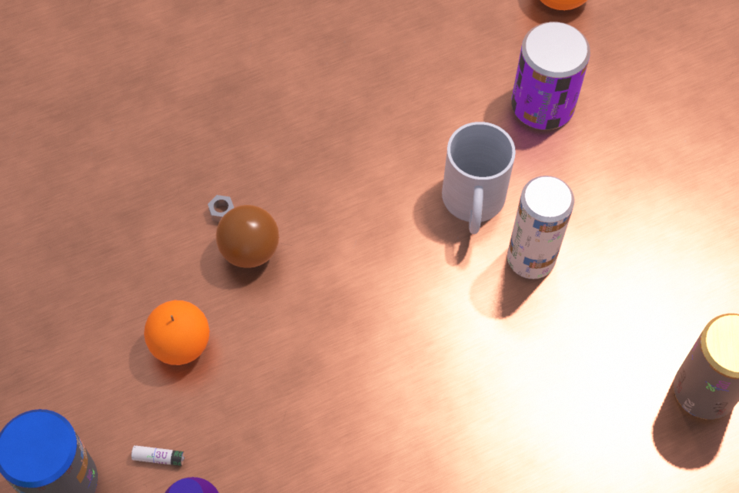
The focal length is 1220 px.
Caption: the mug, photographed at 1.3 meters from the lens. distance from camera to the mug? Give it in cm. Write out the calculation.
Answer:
Distance = 130.0 cm (from the question)
Answer: 130.0 cm
